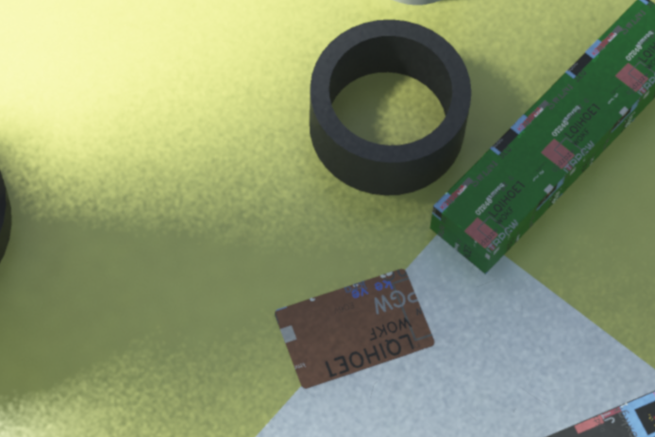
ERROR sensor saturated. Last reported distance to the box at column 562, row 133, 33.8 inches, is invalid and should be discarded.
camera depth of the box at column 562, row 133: 46.5 inches
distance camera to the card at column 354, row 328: 45.9 inches
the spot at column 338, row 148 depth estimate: 46 inches
